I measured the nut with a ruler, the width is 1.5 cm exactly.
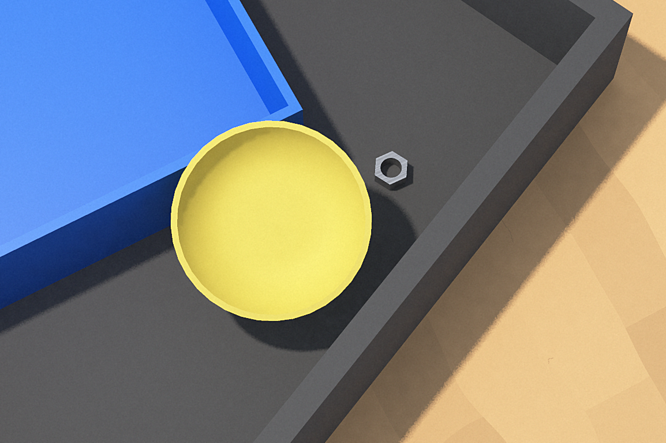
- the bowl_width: 8.8 cm
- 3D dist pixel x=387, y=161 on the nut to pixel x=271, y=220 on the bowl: 7.5 cm
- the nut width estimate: 1.5 cm
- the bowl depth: 85.8 cm
